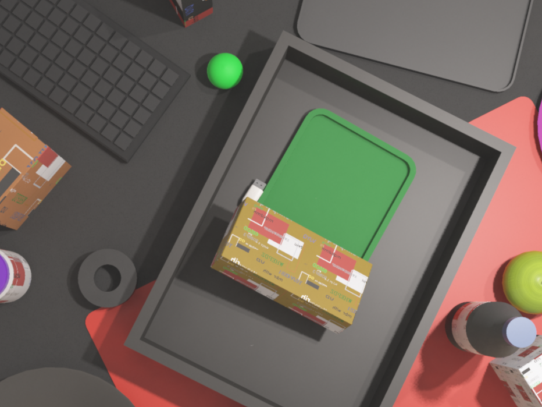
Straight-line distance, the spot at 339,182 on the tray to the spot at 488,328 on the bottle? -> 274 mm.
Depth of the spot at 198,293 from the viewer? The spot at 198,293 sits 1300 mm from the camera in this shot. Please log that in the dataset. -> 1300 mm.
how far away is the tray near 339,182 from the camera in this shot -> 1316 mm.
